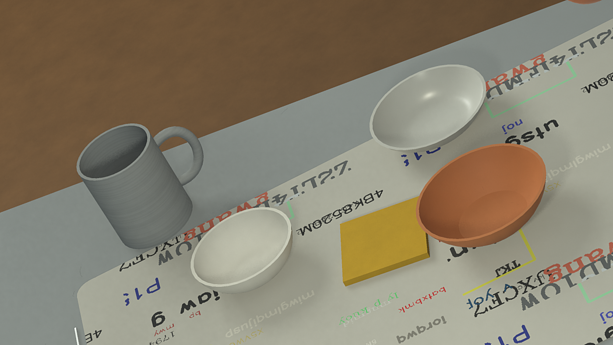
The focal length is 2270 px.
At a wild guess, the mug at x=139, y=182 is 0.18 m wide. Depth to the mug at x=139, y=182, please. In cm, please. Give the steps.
Actual size: about 11.5 cm
Endpoints: (100, 208), (200, 144)
Size in the image = sqrt((200 - 100)^2 + (208 - 144)^2) = 119 px
Depth = focal length * actual size / size in the image = 2270 * 11.5 / 119 = 219.4 cm
